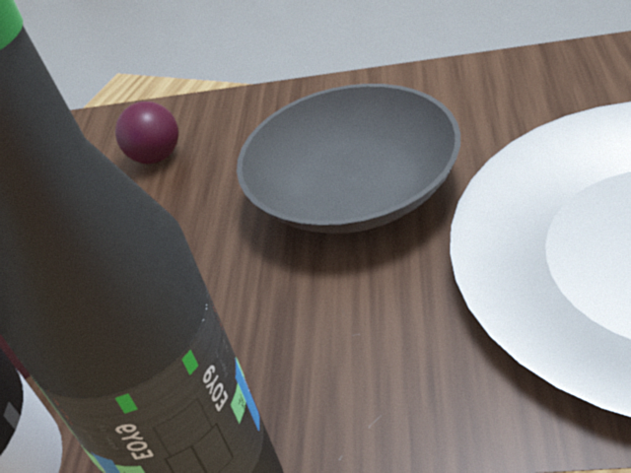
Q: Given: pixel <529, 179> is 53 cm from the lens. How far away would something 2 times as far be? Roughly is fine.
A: 106 cm
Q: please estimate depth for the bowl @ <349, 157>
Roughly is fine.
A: Around 60 cm
